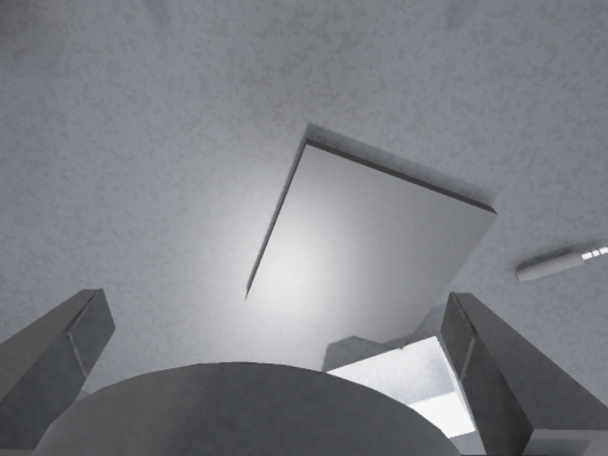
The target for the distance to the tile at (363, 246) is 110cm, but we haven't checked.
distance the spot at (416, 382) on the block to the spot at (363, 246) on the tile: 9.4cm.
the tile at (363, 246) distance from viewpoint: 21.1cm.
